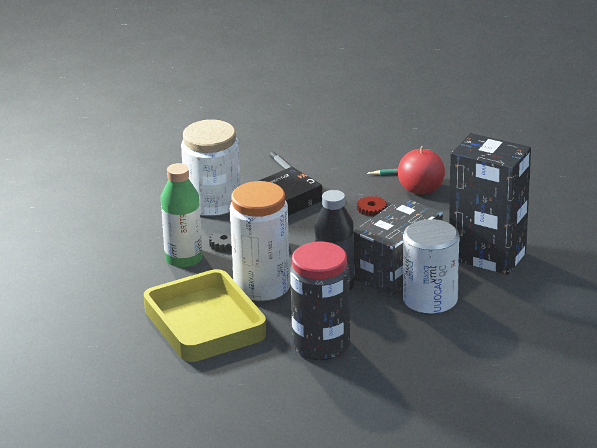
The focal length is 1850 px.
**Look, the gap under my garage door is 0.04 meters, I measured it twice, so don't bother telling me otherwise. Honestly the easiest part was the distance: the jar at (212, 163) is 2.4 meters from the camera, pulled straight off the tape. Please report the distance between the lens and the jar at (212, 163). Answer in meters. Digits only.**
2.4

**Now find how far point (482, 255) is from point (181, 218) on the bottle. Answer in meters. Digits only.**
0.38

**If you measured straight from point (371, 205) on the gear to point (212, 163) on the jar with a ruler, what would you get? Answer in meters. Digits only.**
0.22

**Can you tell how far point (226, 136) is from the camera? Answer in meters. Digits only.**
2.4

